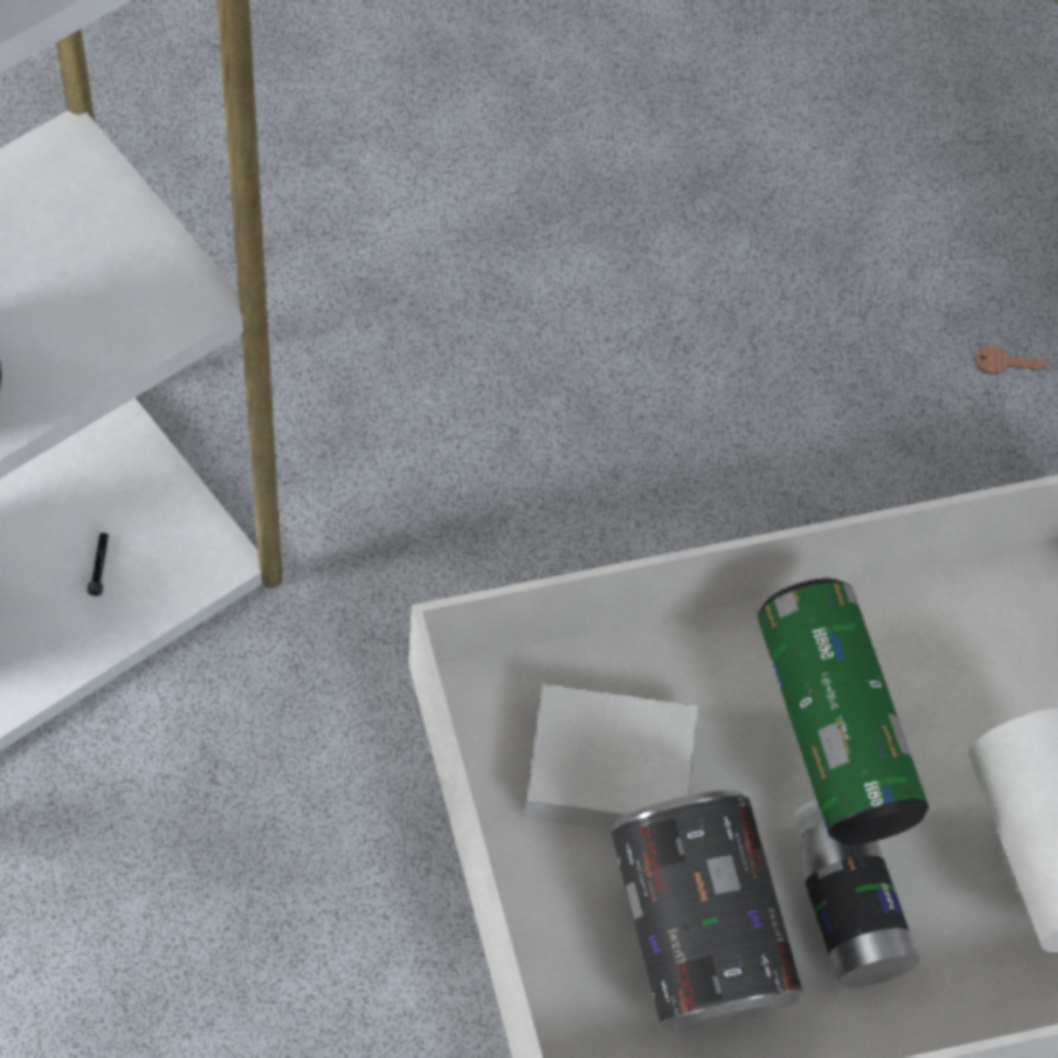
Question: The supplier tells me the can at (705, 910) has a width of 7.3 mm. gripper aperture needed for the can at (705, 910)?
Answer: About 7.3 centimeters, going by the photo. Is 7.3 mm a typo?

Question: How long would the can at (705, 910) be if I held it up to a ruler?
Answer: 11.2 centimeters or so.

